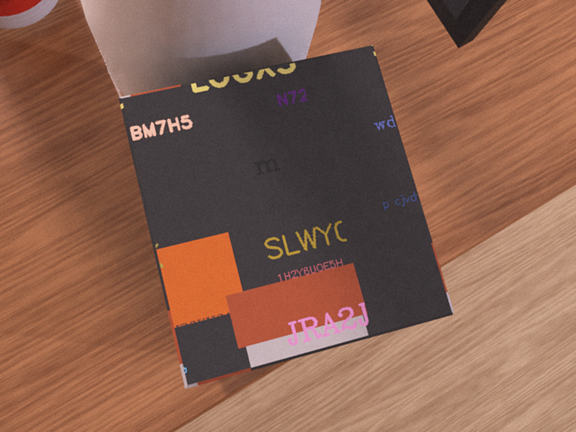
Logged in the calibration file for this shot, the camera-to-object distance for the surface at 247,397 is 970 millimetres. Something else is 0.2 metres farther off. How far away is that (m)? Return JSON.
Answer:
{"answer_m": 1.17}
